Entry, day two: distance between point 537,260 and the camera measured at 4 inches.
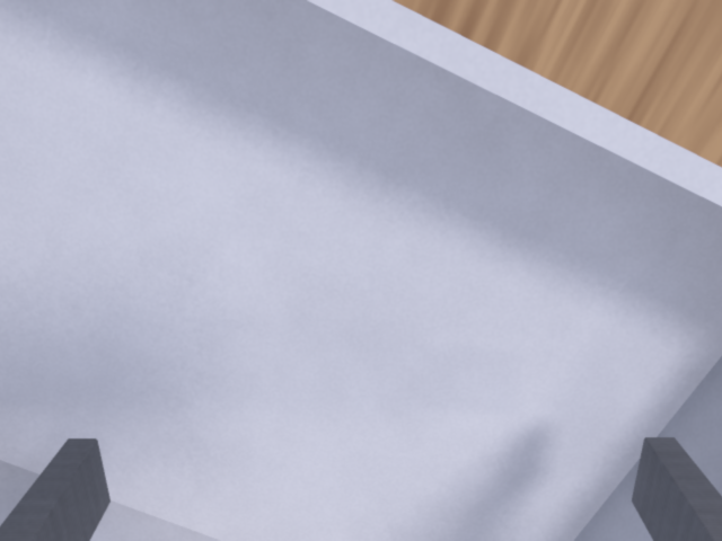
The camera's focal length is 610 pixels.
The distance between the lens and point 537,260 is 4 inches.
